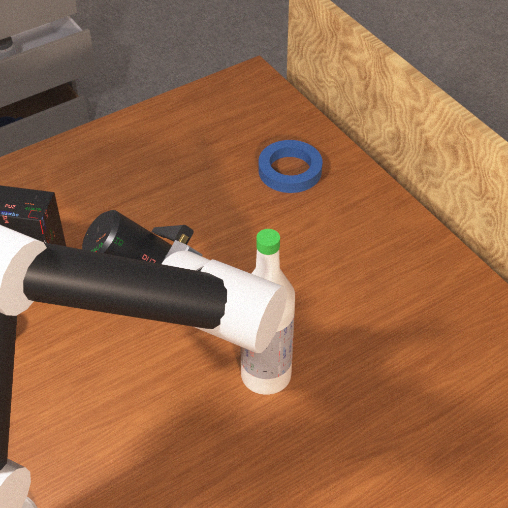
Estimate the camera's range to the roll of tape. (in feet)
around 5.5 ft
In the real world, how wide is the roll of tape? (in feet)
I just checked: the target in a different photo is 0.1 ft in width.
around 0.4 ft
